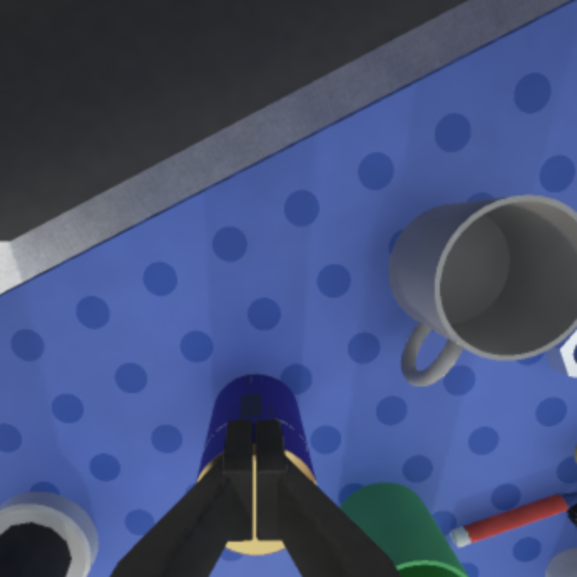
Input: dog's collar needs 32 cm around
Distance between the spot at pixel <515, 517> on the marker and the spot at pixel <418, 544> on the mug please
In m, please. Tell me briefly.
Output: About 0.122m, straight-line.
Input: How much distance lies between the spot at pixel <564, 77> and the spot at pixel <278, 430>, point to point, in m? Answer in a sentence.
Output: My estimate is 0.319m.
